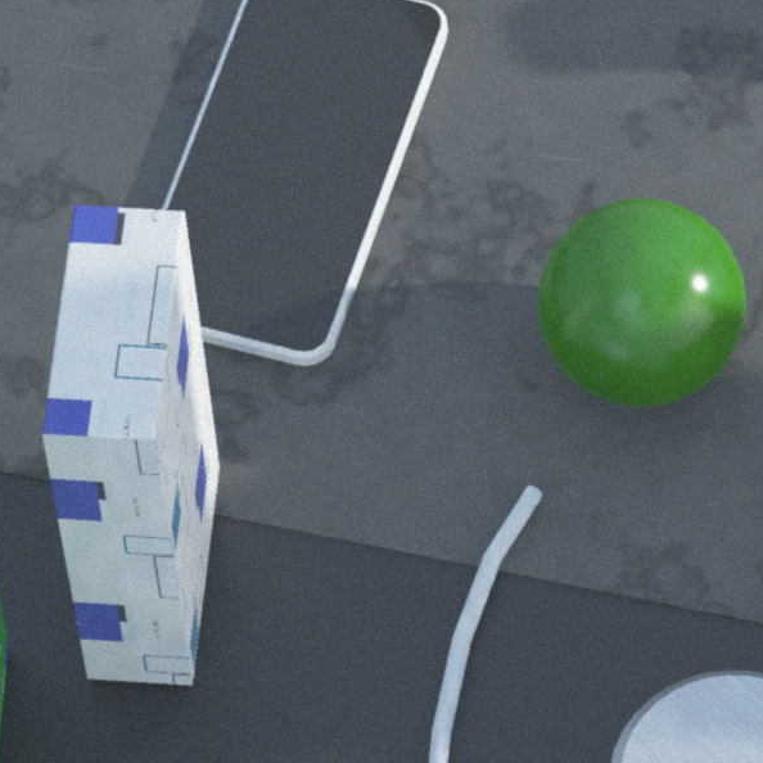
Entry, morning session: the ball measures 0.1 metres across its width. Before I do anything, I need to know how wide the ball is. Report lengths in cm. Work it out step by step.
Physical size ≈ 10.0 cm (given)
No estimate is needed, so the answer is 10.0 cm.
